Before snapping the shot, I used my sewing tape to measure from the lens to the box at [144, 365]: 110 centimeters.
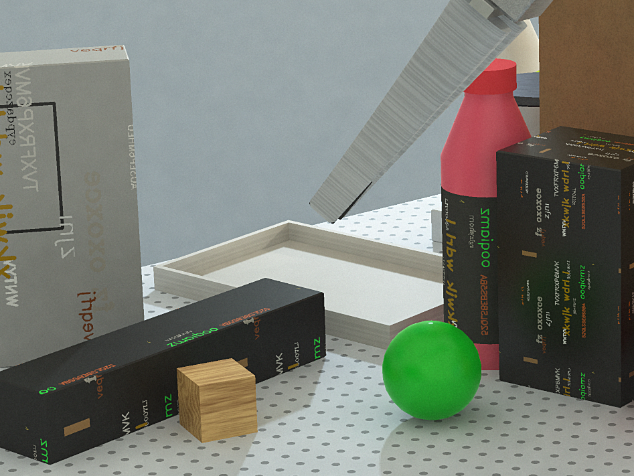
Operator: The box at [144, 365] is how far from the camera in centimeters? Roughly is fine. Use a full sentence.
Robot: The camera is separated from the box at [144, 365] by 110 centimeters.
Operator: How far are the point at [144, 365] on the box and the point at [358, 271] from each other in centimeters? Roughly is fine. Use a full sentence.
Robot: The segment joining the point at [144, 365] on the box and the point at [358, 271] has a length of 23 centimeters.
